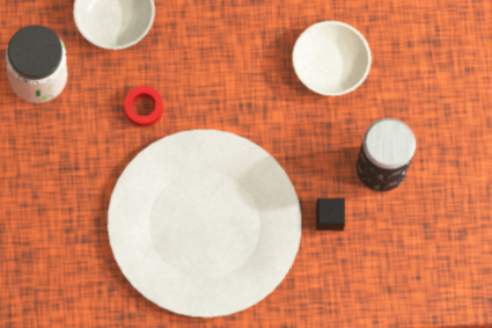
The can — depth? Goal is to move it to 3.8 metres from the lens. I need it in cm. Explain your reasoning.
Real size ≈ 6.3 cm
Edge pixels: (361, 146), (409, 163)
Size in the image = √((409 − 361)² + (163 − 146)²) = 51 px
Focal length ≈ 2750 px
Distance from the camera = focal length × real size / size in the image = 2750 × 6.3 / 51 = 339.7 cm
